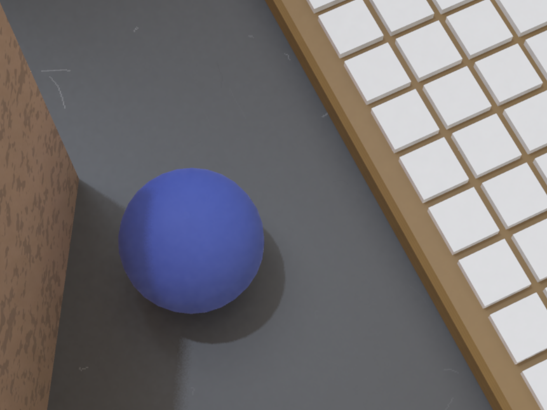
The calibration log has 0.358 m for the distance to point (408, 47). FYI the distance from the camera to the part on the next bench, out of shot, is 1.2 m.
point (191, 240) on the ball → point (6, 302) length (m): 0.056
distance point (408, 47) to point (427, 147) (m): 0.036
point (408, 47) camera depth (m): 0.358
